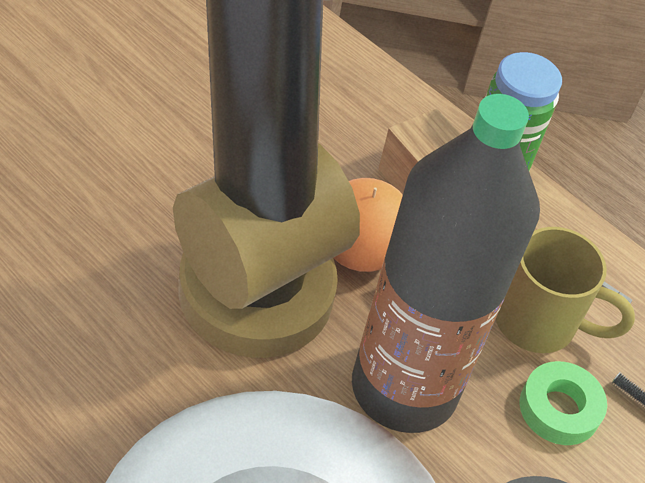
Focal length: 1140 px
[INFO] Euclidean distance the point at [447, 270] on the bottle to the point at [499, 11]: 140 cm.
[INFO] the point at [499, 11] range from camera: 203.3 cm.
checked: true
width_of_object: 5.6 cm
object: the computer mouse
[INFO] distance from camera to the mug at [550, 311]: 90.1 cm.
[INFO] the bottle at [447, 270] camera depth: 72.3 cm.
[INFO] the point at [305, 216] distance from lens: 83.2 cm.
